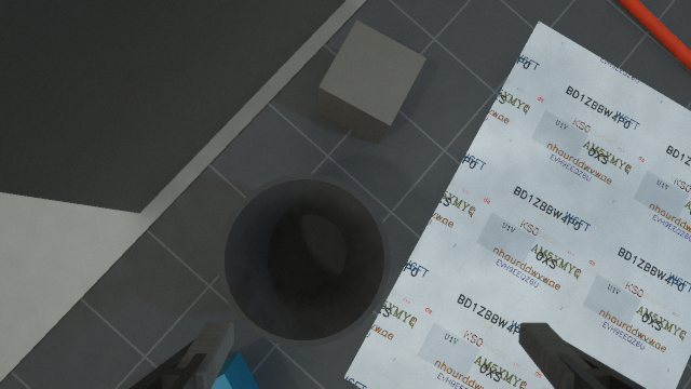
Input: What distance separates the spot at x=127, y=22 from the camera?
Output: 53 centimetres
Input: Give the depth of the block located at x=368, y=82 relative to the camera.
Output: 25.1 centimetres
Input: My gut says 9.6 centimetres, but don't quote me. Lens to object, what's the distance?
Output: 25.1 centimetres
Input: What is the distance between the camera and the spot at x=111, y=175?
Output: 77.6 centimetres
